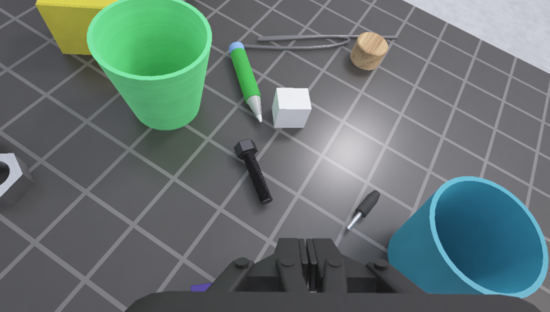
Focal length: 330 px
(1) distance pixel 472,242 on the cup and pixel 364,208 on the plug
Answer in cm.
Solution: Around 7.6 cm, point to point.
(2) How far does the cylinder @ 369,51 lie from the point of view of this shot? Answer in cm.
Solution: 32.1 cm from the camera.
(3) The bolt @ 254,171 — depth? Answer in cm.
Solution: It's about 25.4 cm away.
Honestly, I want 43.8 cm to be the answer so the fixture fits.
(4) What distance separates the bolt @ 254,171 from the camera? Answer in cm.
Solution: The depth is 25.4 cm.
